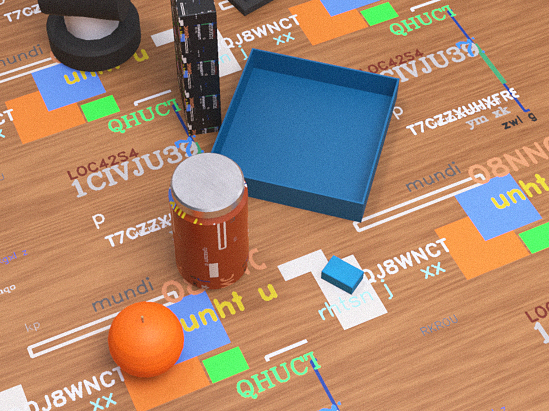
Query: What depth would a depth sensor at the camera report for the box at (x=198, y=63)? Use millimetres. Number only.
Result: 1245
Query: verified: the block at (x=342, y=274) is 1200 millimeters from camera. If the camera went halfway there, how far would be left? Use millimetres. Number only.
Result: 600
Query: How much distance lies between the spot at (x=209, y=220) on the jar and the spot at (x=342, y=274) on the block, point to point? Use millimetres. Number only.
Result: 176
